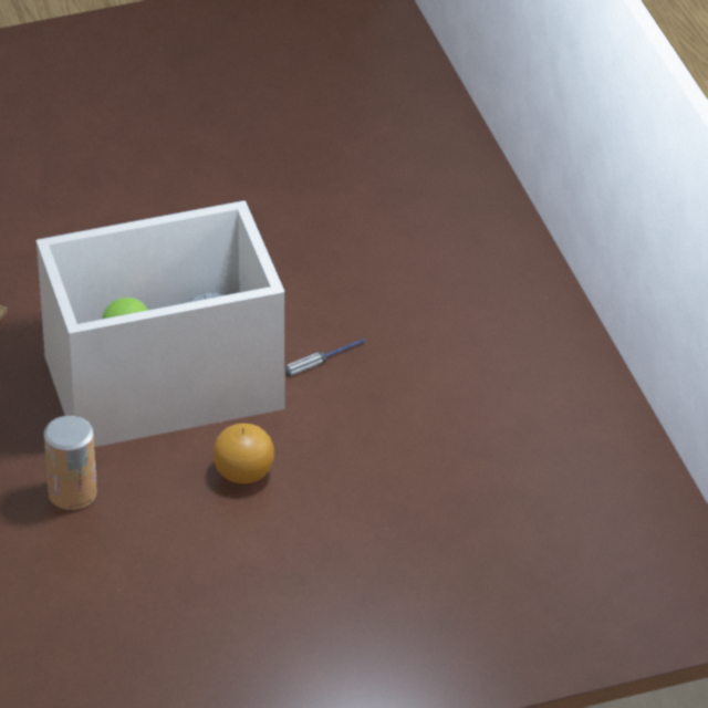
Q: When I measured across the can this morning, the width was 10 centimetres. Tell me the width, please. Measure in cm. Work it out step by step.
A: True size ≈ 10.0 cm (given)
There's nothing to calculate: the width is 10.0 cm.
